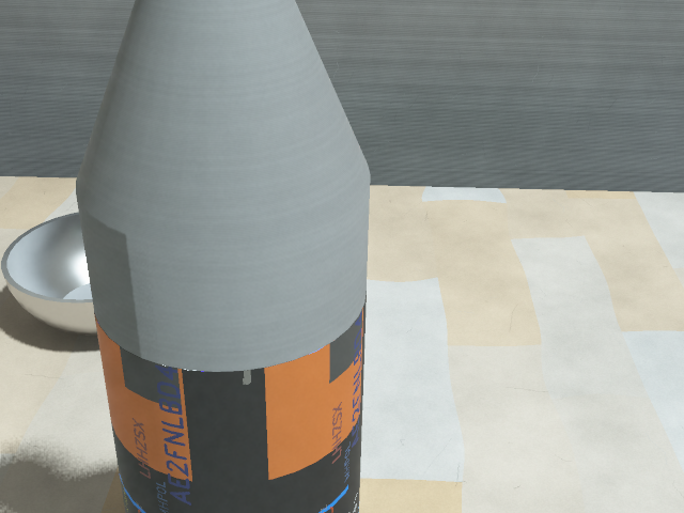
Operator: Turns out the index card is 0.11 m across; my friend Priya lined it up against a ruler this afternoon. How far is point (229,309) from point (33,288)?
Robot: 0.321 m
